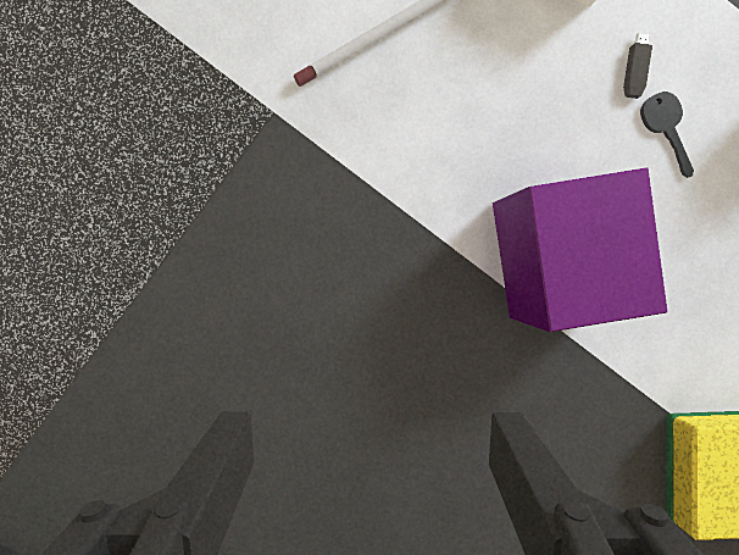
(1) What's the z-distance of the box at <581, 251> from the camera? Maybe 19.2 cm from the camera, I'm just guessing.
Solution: I'd estimate 23.7 cm.
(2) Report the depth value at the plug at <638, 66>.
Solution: The depth is 29.3 cm.
